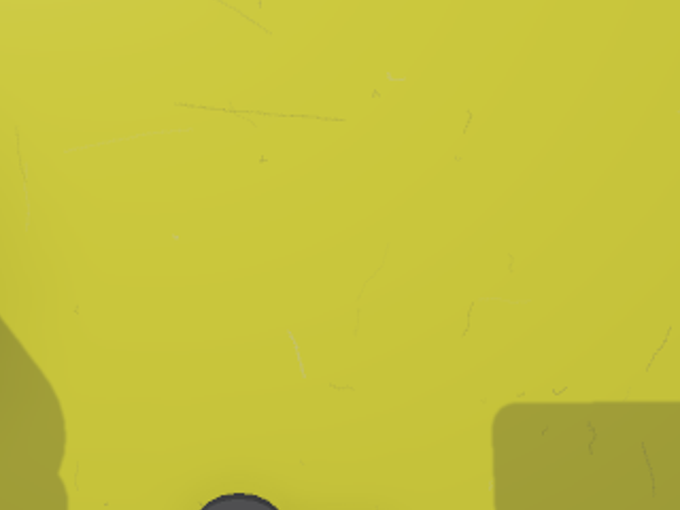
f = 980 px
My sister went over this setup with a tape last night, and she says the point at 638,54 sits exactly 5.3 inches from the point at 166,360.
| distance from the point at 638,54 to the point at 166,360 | 5.3 inches |
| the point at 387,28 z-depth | 9.3 inches |
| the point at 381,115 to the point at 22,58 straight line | 3.4 inches |
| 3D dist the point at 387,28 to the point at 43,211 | 3.7 inches |
